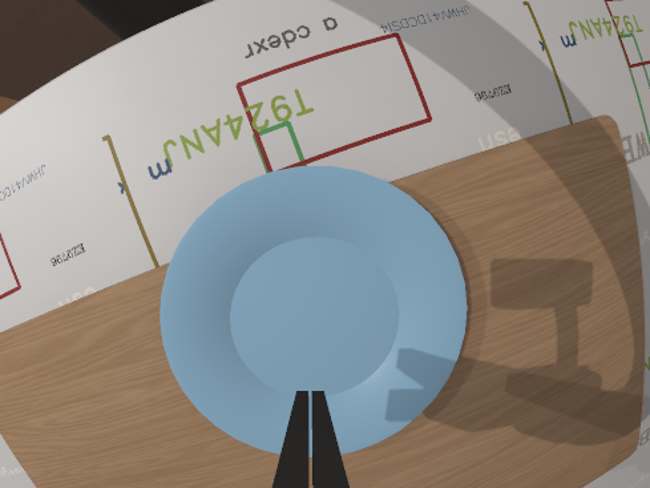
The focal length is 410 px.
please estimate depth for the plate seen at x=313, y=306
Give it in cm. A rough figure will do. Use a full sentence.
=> Measured from the camera, the plate seen at x=313, y=306 is 21 centimetres away.
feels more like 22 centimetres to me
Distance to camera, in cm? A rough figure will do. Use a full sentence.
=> The distance from the camera to the plate seen at x=313, y=306 is 21 centimetres.
